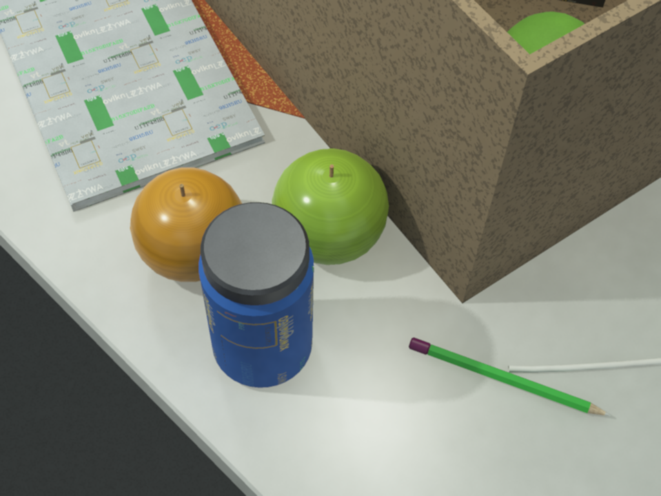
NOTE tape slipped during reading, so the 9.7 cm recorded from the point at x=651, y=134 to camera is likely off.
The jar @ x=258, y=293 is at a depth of 51.5 cm.
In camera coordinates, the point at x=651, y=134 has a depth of 62.5 cm.
